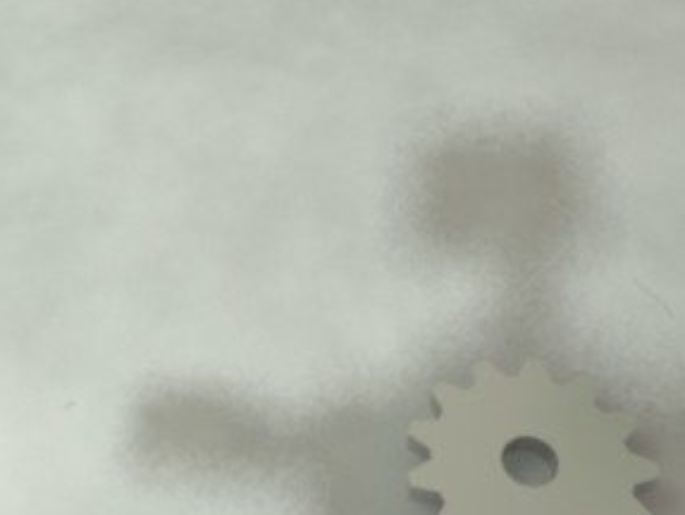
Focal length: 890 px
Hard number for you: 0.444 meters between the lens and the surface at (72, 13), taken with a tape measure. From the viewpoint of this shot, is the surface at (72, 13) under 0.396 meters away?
nope
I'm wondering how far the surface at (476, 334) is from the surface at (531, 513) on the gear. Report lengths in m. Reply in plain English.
The surface at (531, 513) on the gear and the surface at (476, 334) are 0.071 meters apart.
